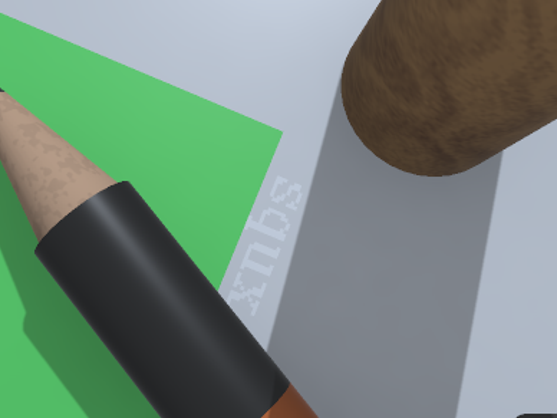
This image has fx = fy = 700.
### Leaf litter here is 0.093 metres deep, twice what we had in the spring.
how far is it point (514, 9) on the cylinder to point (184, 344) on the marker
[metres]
0.058 metres

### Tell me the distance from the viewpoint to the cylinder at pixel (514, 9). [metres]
0.075 metres

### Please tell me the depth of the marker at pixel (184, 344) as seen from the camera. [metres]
0.096 metres

